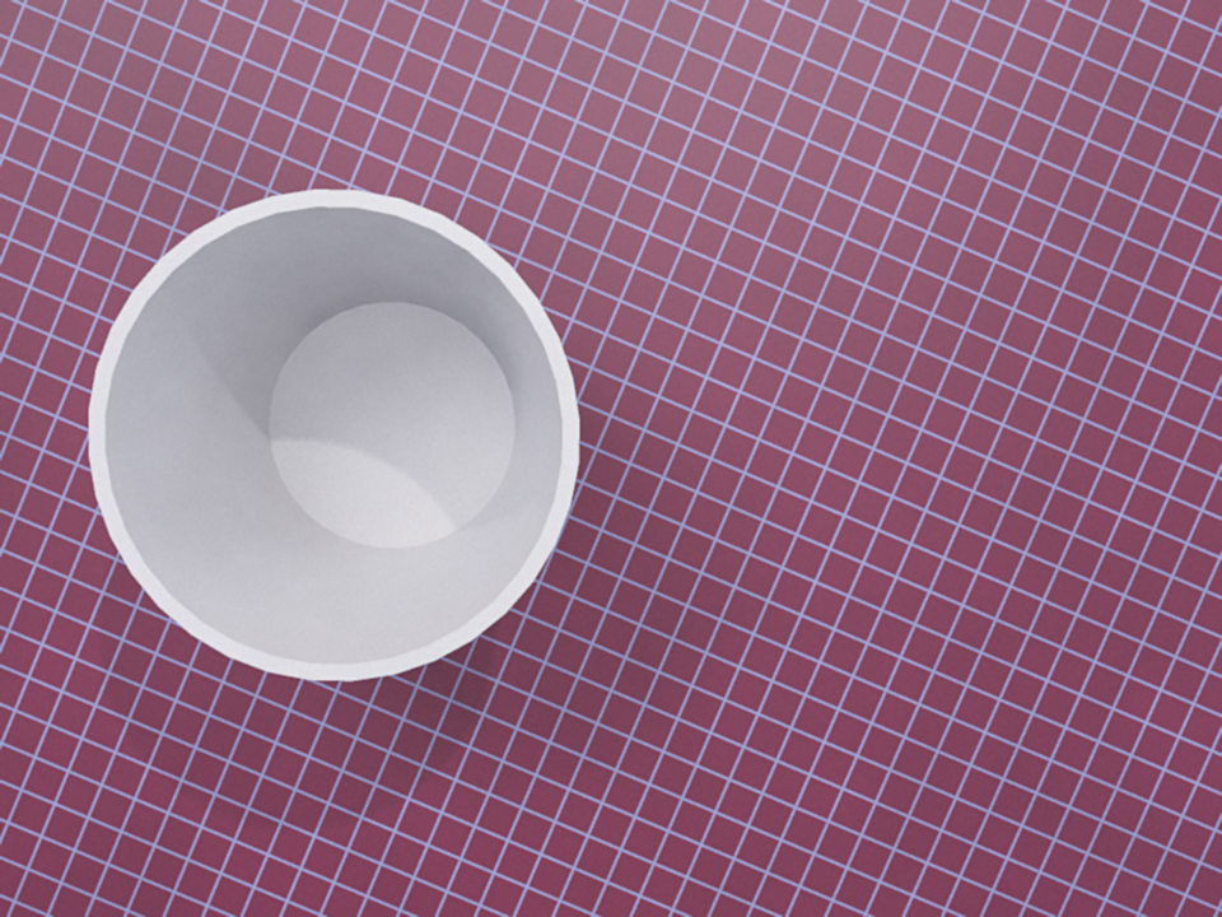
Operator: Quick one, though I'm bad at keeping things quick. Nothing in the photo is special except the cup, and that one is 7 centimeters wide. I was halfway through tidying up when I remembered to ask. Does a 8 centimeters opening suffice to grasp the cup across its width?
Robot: yes
